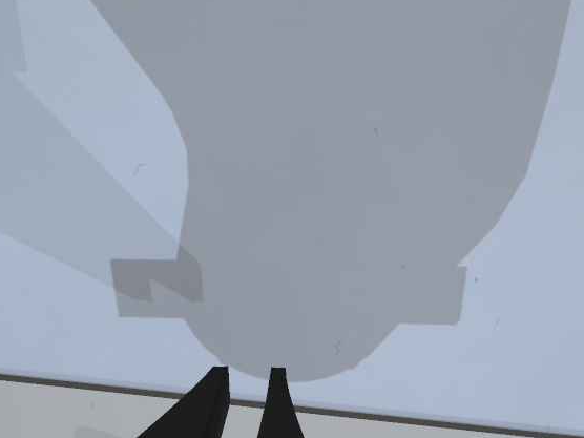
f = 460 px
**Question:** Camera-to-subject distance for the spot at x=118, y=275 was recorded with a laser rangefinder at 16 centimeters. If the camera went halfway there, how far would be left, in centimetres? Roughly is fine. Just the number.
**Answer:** 8

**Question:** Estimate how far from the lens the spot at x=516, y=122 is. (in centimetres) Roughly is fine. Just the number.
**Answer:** 14

